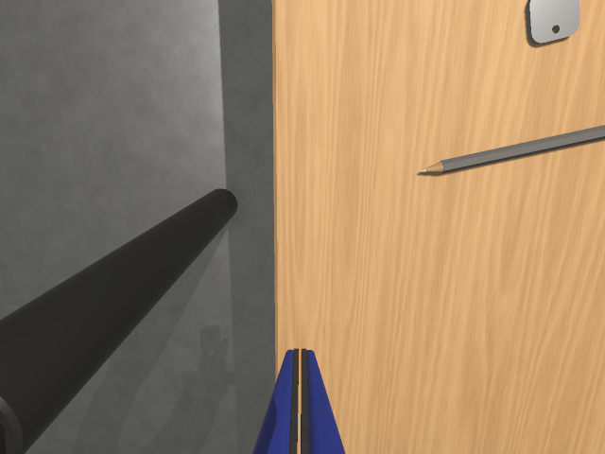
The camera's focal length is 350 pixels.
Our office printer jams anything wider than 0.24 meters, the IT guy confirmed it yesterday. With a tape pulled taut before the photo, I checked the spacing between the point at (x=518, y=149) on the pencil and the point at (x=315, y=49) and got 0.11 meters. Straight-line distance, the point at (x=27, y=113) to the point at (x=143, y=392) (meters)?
0.785 m

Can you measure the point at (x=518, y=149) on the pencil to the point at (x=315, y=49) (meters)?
According to the information above, 0.11 m.

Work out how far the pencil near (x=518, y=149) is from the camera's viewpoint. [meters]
It's 0.171 m away.

